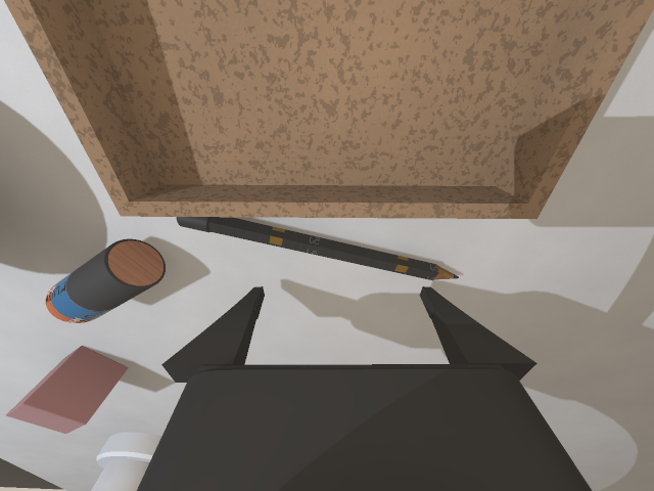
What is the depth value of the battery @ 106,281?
9.9 centimeters
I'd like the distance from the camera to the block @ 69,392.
15.3 centimeters
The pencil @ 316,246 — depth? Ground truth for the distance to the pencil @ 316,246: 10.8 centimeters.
10.8 centimeters
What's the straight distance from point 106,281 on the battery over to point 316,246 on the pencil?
9.3 centimeters
